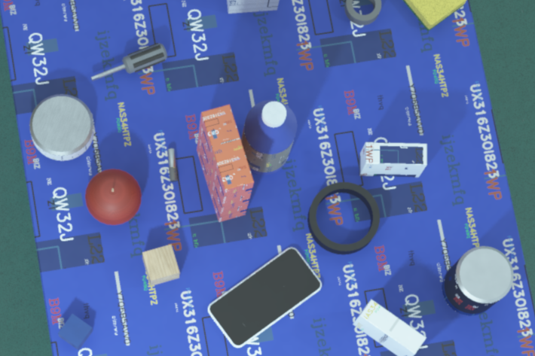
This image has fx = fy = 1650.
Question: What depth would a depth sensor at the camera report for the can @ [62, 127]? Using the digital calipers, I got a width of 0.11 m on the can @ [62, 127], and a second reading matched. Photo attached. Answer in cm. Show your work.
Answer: Real size ≈ 11.0 cm (given)
Endpoints: (31, 132), (93, 122)
Apparent size = sqrt((93 - 31)^2 + (132 - 122)^2) = 63 px
Distance from the camera = focal length * real size / apparent size = 1650 * 11.0 / 63 = 288.1 cm
